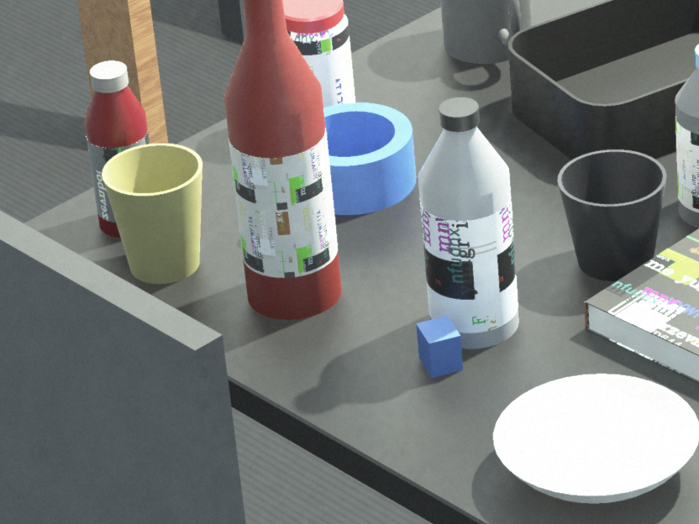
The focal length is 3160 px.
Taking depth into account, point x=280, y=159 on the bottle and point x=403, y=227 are 0.7 ft apart.
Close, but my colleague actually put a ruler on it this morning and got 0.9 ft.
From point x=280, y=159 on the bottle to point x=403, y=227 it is 0.9 ft.
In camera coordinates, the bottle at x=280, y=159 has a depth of 10.3 ft.
